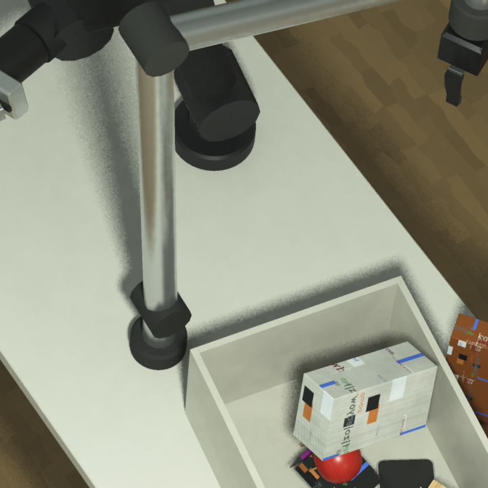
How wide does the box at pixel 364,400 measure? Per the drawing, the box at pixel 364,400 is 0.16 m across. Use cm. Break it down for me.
Real span ≈ 16.0 cm (your figure)
There's nothing to calculate: the width is 16.0 cm.
